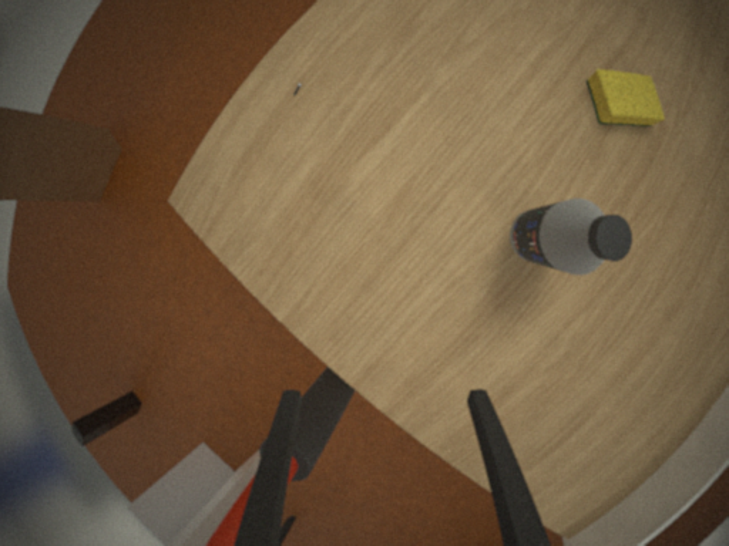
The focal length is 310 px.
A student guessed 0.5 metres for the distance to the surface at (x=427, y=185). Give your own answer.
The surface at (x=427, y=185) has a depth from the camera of 0.34 metres.
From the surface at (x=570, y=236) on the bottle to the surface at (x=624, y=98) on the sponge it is 0.25 metres.
